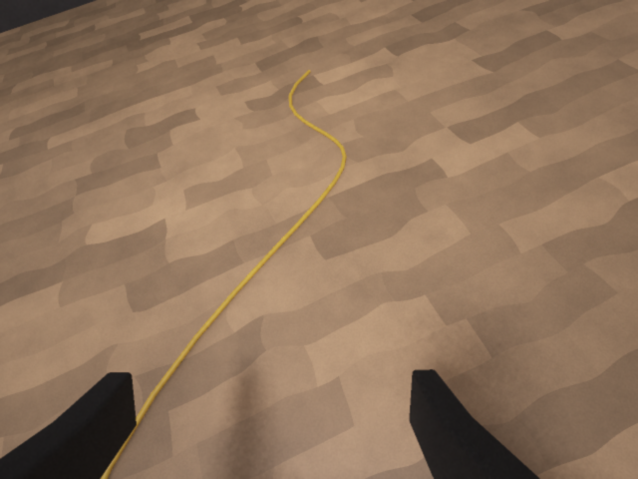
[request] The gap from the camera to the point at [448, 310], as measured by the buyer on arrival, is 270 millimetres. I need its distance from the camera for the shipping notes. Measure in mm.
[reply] 270 millimetres
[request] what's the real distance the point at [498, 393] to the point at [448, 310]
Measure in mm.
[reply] 63 millimetres
